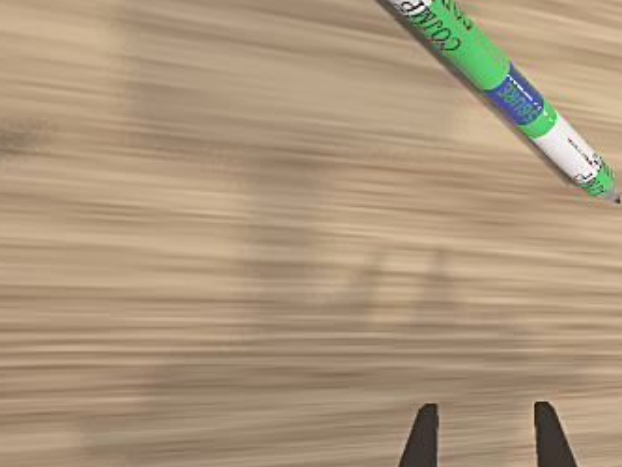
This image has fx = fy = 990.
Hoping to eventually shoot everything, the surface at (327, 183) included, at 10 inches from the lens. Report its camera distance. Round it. About 9 inches.
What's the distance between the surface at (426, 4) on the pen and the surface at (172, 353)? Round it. About 5 inches.
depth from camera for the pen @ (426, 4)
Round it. About 8 inches.
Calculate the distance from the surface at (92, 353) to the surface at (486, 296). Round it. About 4 inches.
